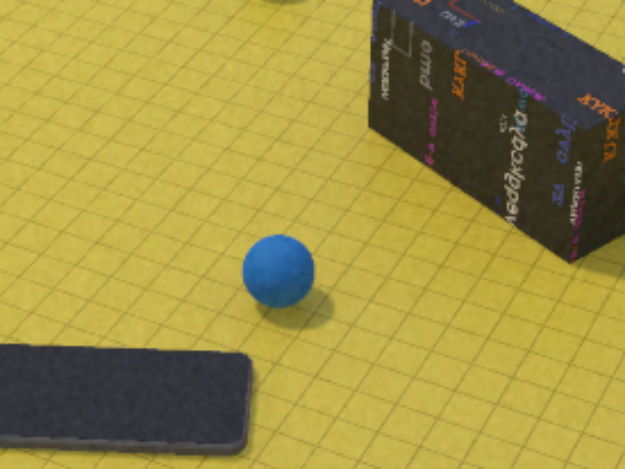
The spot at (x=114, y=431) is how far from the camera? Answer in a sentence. It's 36 in away.
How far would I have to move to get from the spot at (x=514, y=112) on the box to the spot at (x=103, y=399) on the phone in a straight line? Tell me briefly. 11 in or so.
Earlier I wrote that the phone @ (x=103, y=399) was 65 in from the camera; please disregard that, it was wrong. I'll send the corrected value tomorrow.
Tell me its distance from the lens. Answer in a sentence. The phone @ (x=103, y=399) sits about 37 in away.
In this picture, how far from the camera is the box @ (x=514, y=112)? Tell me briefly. Somewhere near 40 in.
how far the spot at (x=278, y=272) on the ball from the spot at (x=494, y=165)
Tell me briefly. Close to 6 in.
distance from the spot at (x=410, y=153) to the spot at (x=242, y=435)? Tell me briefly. Estimated: 11 in.
